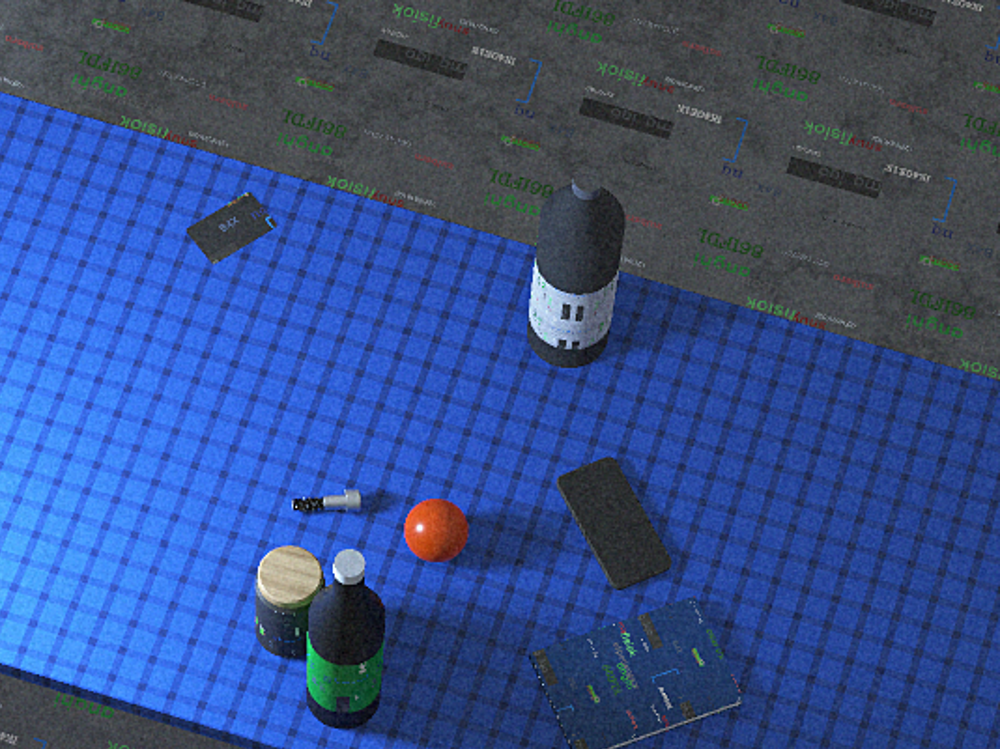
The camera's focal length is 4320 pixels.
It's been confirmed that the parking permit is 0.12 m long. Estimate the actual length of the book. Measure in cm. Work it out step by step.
Distance from the camera ≈ 442.8 cm
Opposite edges: (552, 708), (720, 649)
Size in pixels = √((720 - 552)² + (708 - 649)²) = 178 px
Real size = distance from the camera · size in pixels / focal length = 442.8 · 178 / 4320 = 18.2 cm
